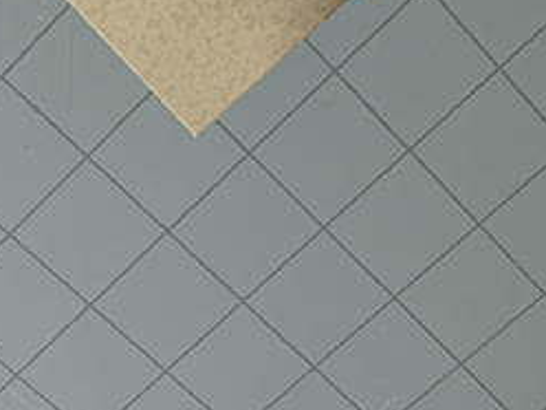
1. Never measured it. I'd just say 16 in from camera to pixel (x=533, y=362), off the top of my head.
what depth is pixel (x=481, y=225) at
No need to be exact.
14 in
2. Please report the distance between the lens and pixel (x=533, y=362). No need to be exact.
15 in
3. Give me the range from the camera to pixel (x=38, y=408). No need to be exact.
14 in
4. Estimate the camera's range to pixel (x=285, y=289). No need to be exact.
14 in
